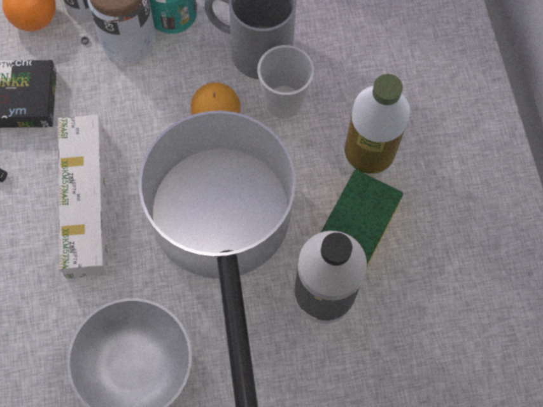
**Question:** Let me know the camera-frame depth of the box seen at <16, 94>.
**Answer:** Approximately 108.1 cm

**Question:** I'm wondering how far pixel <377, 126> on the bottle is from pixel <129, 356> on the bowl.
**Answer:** Approximately 37.1 cm

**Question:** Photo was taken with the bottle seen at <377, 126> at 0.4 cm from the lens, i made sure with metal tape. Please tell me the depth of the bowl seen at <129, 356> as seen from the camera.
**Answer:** Approximately 99.5 cm

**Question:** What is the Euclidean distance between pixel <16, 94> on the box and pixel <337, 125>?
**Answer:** Approximately 39 cm

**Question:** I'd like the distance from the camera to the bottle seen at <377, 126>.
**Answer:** Roughly 96 cm. The 0.4 cm figure must have the wrong number or unit.

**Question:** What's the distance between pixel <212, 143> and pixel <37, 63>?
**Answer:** Approximately 23.9 cm

